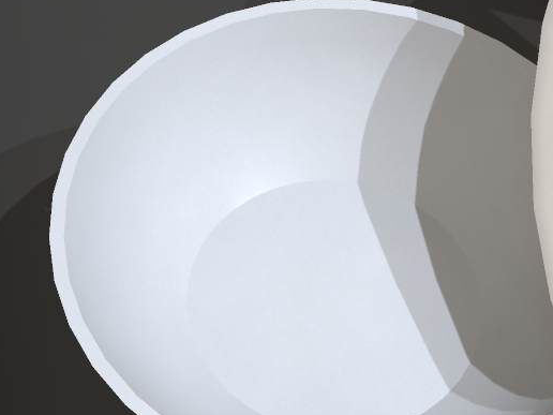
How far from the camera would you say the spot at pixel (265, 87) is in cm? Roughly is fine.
~44 cm
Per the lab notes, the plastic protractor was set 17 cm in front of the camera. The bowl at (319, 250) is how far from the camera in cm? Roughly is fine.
~44 cm
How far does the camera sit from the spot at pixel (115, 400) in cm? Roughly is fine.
~47 cm
